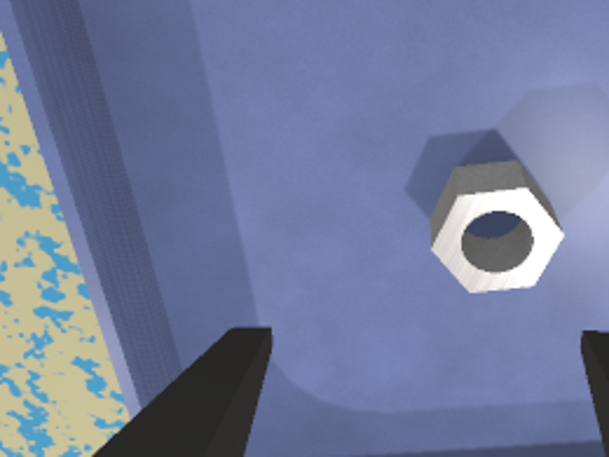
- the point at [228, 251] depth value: 23.8 centimeters
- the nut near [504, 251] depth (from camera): 20.7 centimeters
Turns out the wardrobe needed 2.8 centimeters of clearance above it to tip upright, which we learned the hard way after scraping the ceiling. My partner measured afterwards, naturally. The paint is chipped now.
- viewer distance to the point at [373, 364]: 25.7 centimeters
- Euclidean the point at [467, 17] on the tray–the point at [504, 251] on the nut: 8.4 centimeters
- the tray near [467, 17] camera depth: 17.3 centimeters
